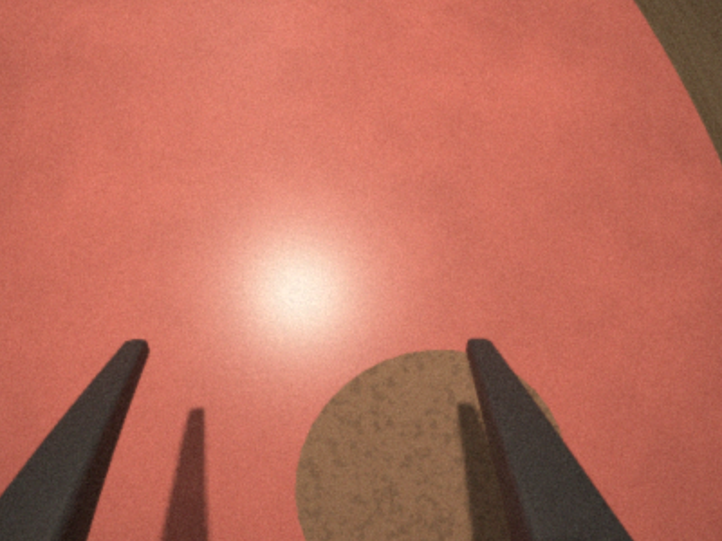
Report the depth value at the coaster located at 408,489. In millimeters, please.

Somewhere near 147 mm.

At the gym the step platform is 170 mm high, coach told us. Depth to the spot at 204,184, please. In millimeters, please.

I'd estimate 179 mm.

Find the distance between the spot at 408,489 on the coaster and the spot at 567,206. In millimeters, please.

Just about 120 mm.

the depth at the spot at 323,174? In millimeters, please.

About 181 mm.

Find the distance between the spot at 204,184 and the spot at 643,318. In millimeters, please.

Close to 175 mm.

